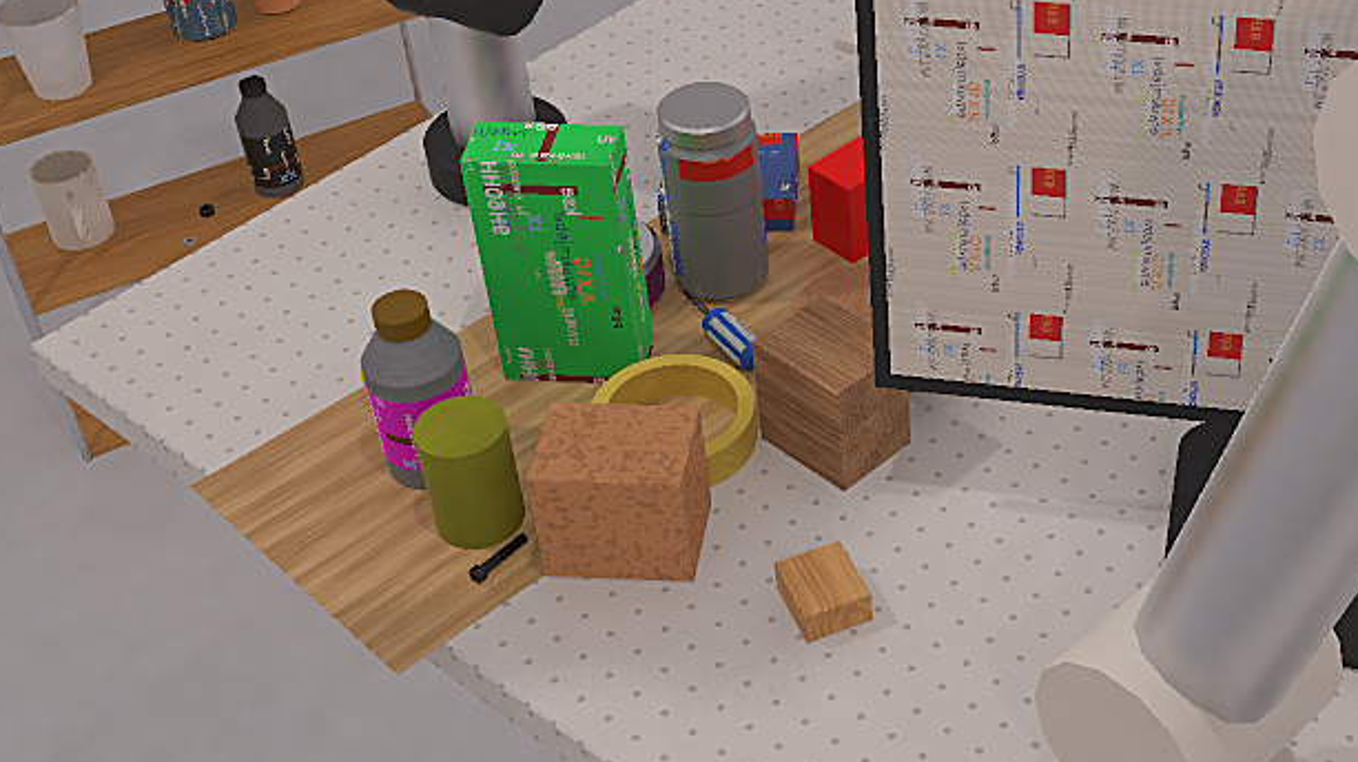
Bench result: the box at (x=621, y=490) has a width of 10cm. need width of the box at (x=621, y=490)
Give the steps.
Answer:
Actual span: about 10.0 cm (as stated)
So the width is 10.0 cm.
